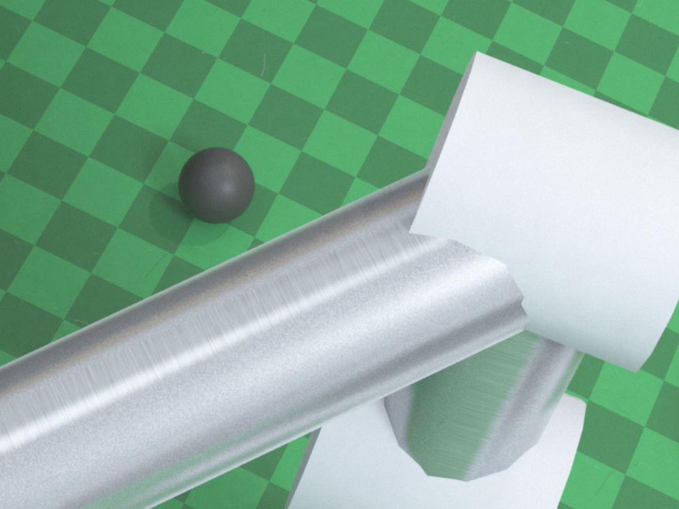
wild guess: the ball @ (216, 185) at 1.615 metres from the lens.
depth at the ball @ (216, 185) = 1.224 metres
